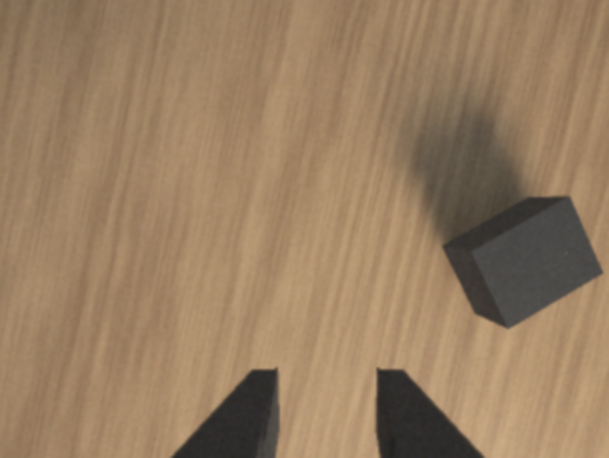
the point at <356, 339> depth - 8.2 inches.
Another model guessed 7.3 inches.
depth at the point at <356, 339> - 8.2 inches.
